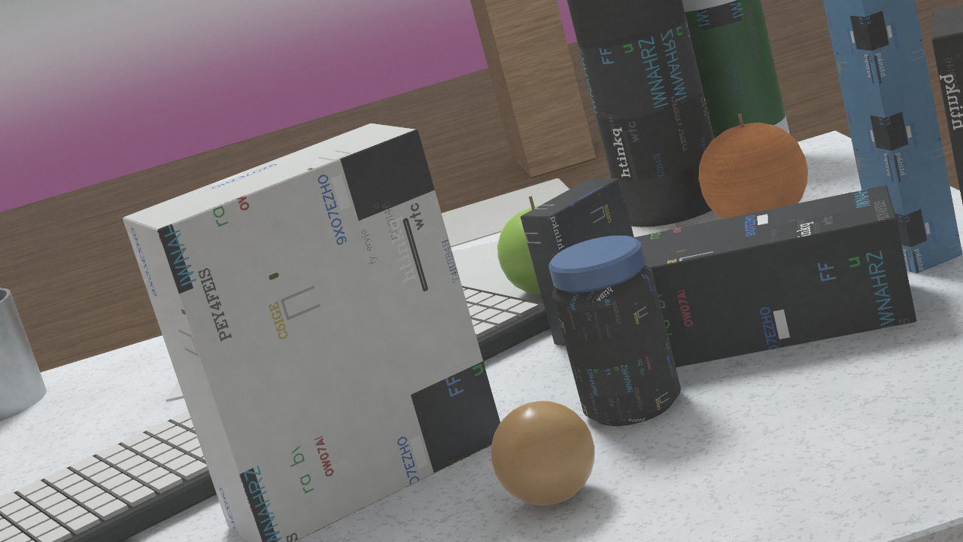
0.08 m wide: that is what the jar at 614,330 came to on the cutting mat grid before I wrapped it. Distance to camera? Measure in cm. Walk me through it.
Real size: about 8.0 cm (as stated)
Opposite edges: (565, 343), (663, 318)
Apparent size = sqrt((663 - 565)^2 + (343 - 318)^2) = 101 px
Focal length: about 1680 px
Distance = focal length * real size / apparent size = 1680 * 8.0 / 101 = 133.1 cm
